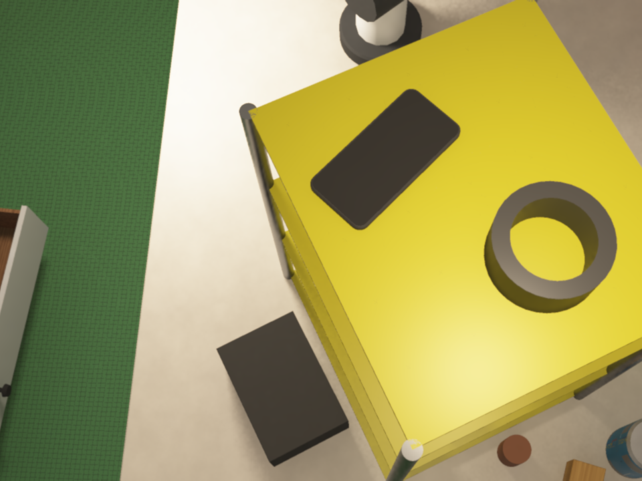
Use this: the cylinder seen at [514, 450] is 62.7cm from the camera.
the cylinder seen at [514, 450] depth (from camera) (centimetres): 62.7
